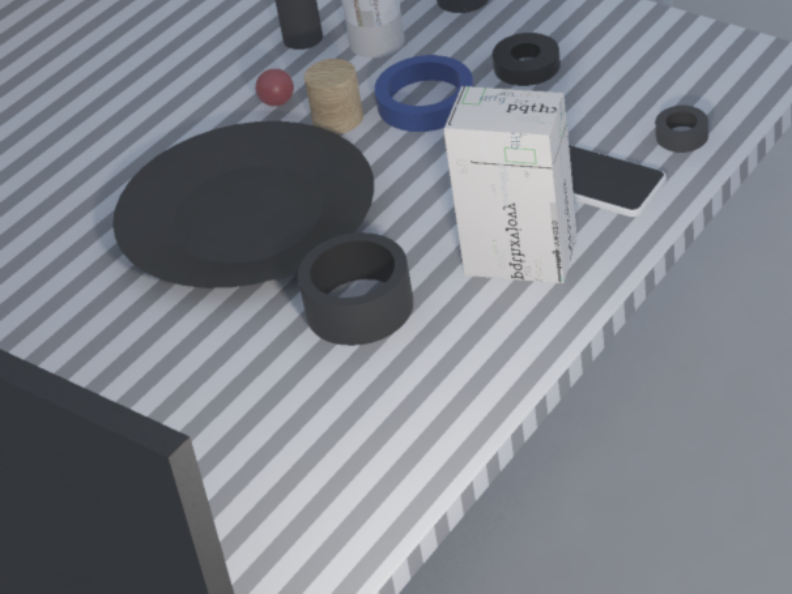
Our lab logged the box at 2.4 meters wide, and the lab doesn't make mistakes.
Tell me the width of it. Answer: Roughly 0.11 meters. The 2.4 meters figure must have the wrong number or unit.
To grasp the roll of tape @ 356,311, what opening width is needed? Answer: 0.09 meters
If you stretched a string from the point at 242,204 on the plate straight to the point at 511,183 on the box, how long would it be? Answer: 0.32 meters
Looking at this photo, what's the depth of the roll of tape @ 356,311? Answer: 1.65 meters
